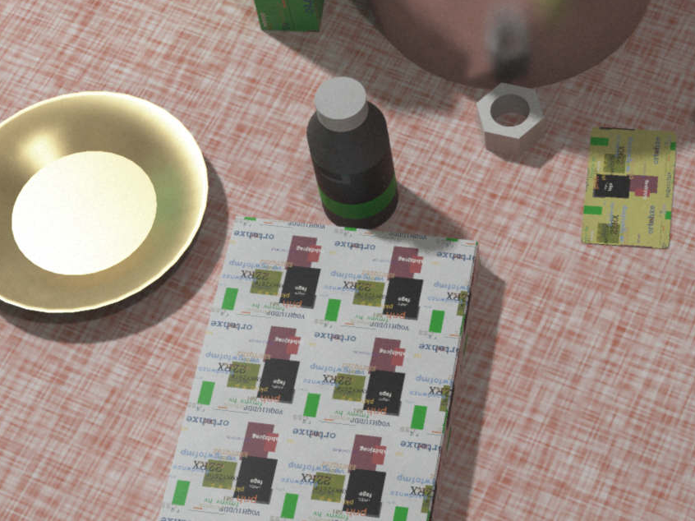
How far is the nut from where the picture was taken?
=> 125 centimetres
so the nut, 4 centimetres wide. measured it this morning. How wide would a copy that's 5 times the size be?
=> 20 centimetres
